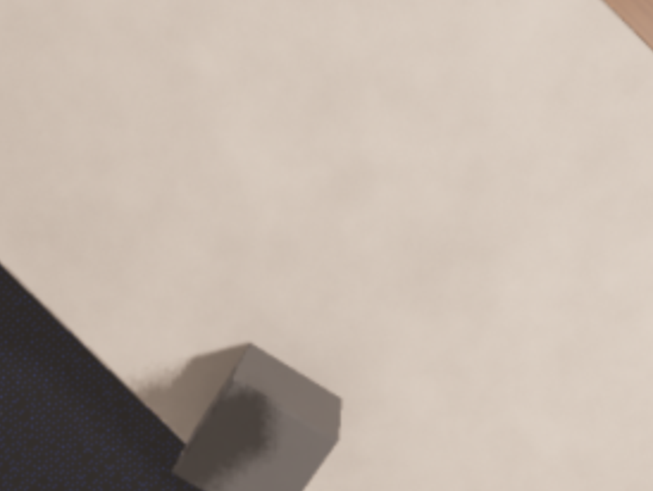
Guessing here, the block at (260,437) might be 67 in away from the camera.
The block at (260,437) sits 11 in from the camera.
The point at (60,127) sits 12.3 in from the camera.
